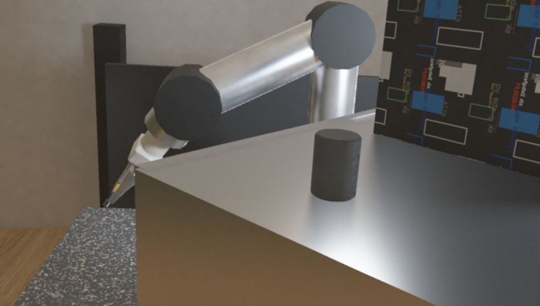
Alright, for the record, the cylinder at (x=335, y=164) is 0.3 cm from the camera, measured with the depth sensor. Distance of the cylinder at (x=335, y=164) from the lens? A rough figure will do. About 0.3 metres, going by the photo. Is 0.3 cm a typo?
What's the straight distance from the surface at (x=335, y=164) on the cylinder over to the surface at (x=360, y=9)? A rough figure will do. 0.61 metres
